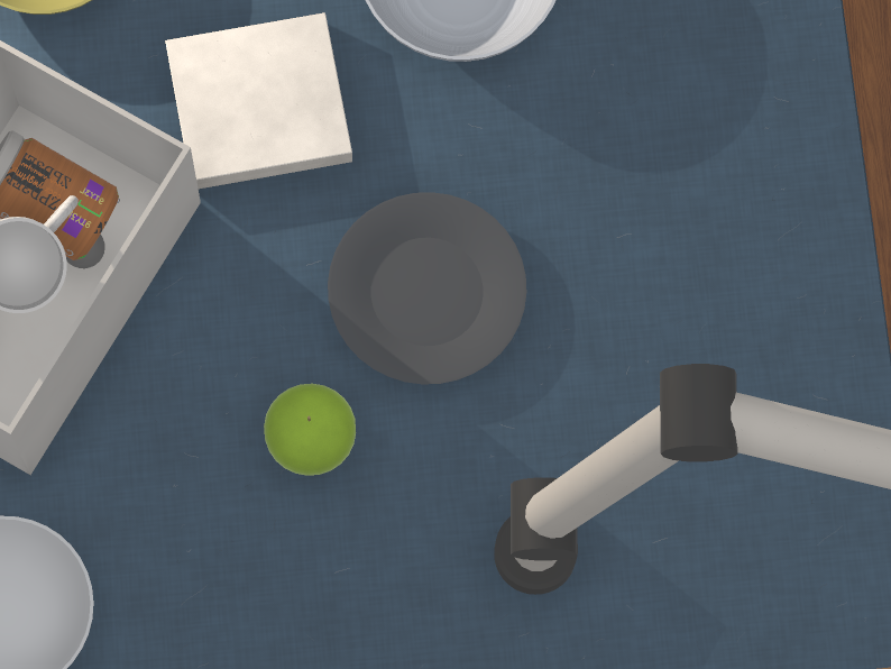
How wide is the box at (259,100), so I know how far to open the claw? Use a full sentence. The width of the box at (259,100) is 0.15 m.
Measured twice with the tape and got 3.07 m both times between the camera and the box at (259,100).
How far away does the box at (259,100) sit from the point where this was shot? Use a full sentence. The box at (259,100) is at a depth of 3.07 m.
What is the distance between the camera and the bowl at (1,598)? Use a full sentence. The bowl at (1,598) sits 2.97 m from the camera.
